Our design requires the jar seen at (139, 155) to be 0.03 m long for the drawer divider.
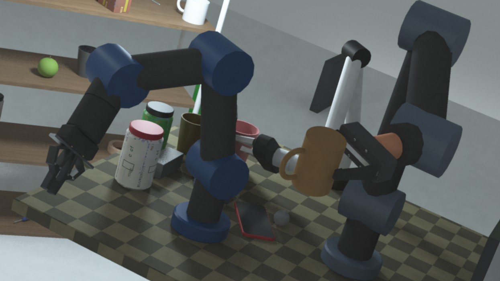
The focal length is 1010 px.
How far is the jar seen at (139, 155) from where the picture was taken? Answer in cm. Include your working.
Actual span: about 15.7 cm
Edges: (131, 189), (148, 121)
Apparent span = sqrt((148 - 131)^2 + (189 - 121)^2) = 70 px
Depth = focal length * actual span / apparent span = 1010 * 15.7 / 70 = 226.5 cm
